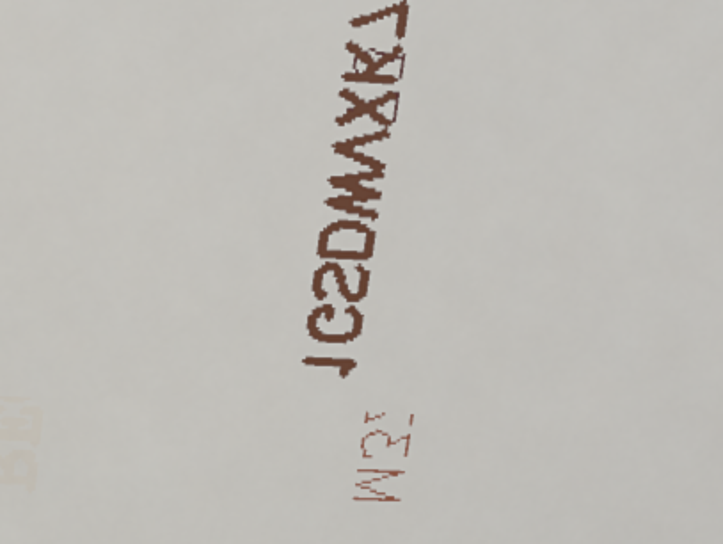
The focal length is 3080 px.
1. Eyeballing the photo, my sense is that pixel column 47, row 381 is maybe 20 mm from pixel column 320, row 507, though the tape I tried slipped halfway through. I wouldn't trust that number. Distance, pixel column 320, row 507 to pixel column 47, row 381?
roughly 23 mm
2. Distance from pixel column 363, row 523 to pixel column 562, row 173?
roughly 31 mm
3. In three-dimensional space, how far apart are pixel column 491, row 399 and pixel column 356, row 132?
roughly 24 mm
